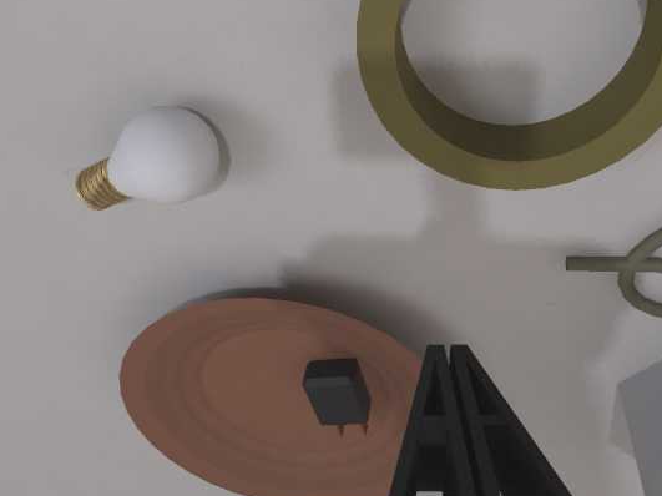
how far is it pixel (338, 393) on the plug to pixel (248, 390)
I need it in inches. 2.3 inches.
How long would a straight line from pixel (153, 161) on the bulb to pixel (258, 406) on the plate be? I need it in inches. 6.8 inches.
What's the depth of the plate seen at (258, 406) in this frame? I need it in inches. 13.5 inches.
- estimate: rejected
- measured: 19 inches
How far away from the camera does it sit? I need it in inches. 19 inches.
